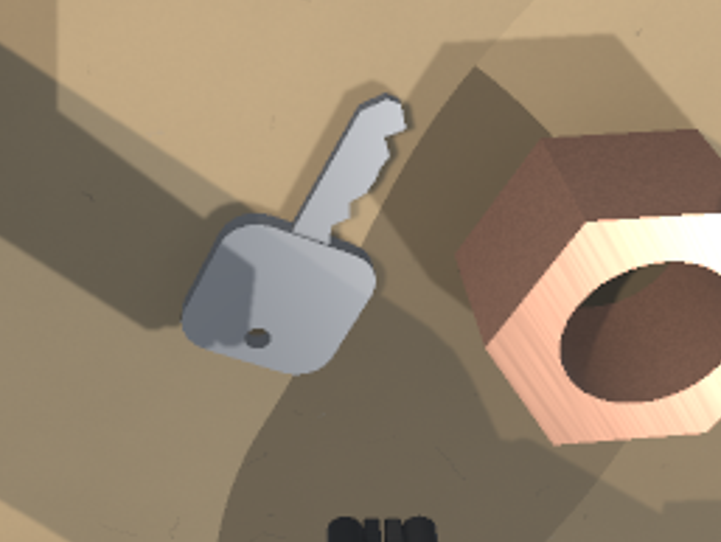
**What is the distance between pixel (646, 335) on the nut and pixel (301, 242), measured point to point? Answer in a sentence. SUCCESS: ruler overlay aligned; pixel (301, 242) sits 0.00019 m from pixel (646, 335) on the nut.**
I think there's been a mix-up: it looks like 0.053 m, not 0.00019 m.

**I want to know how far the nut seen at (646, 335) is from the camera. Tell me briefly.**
Looks like 0.153 m.

